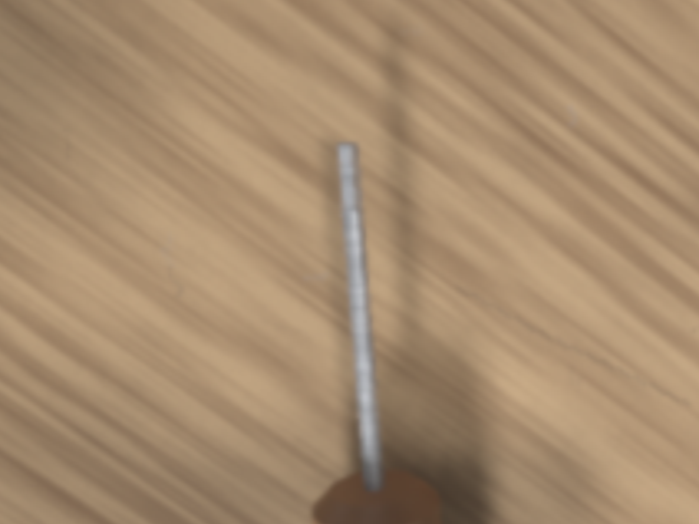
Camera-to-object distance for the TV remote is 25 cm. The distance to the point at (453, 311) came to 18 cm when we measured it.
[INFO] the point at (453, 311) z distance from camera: 18 cm
